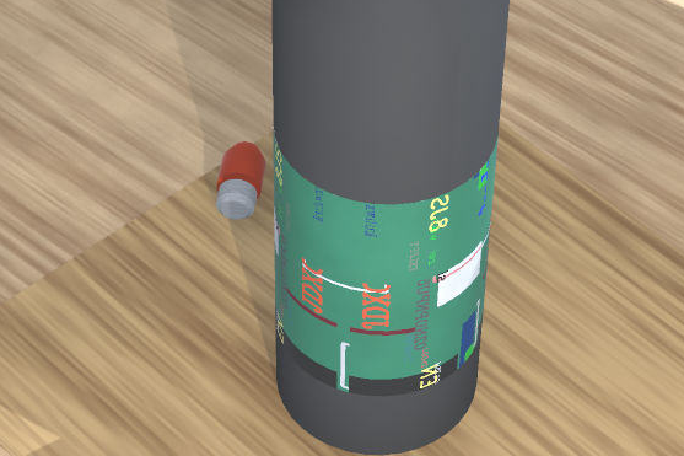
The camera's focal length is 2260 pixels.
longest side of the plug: 37 millimetres
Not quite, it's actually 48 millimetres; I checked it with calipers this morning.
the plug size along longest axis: 48 millimetres
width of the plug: 26 millimetres
